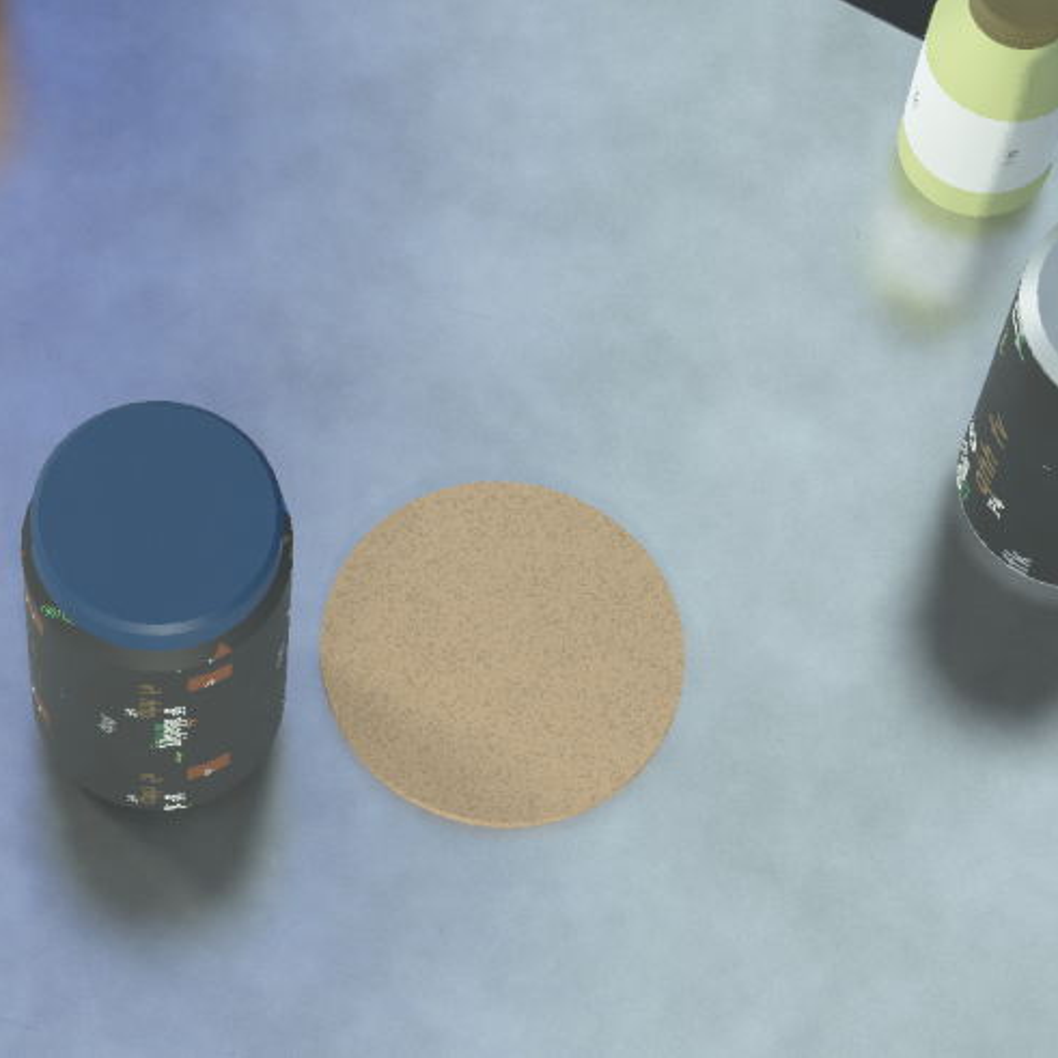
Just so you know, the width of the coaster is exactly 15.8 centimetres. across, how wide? 15.8 centimetres
